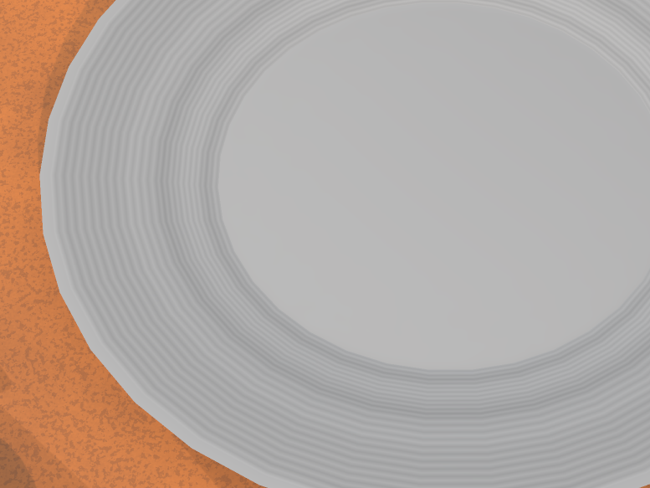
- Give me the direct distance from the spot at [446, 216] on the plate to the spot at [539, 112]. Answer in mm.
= 51
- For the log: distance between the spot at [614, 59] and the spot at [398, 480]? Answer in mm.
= 172
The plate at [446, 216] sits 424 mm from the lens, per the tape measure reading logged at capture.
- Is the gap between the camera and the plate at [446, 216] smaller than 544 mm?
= yes
